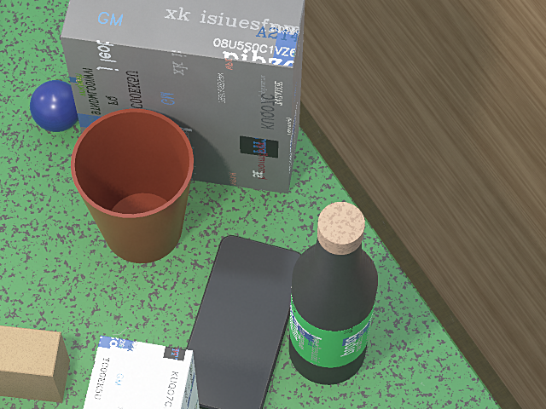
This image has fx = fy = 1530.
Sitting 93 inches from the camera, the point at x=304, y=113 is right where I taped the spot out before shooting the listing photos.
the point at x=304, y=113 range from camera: 93 inches
